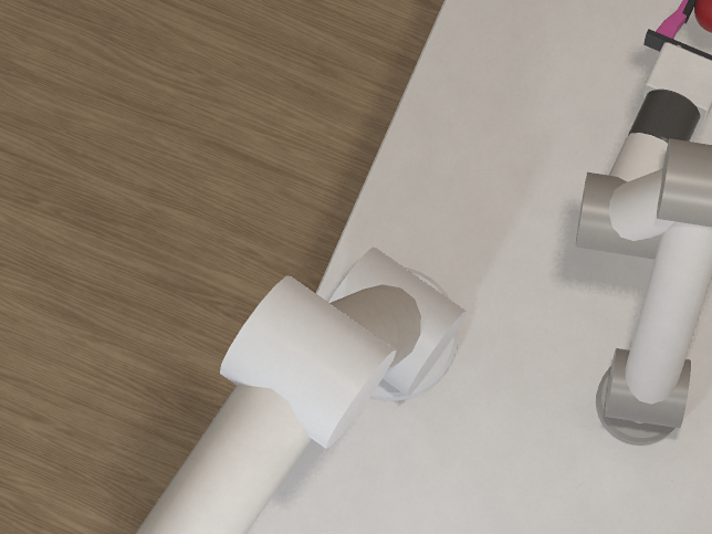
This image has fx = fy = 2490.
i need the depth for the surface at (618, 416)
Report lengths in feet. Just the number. 7.8
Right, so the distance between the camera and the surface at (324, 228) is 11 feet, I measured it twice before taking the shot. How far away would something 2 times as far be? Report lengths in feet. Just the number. 22
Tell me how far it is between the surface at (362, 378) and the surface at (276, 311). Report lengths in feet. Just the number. 0.3
